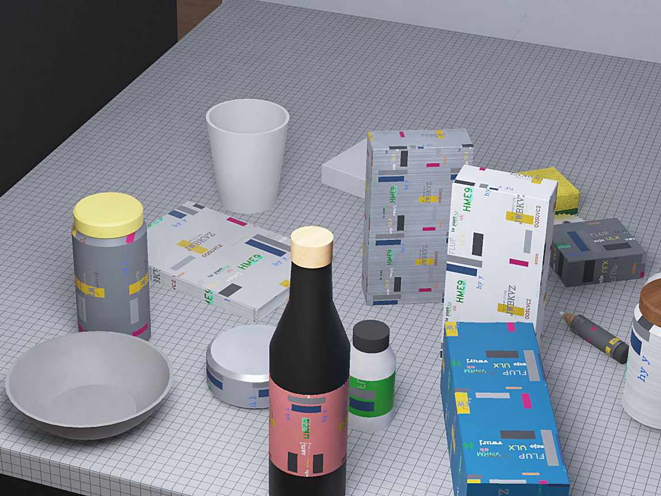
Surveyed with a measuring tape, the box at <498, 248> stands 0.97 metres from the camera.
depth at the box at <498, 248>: 0.97 metres.
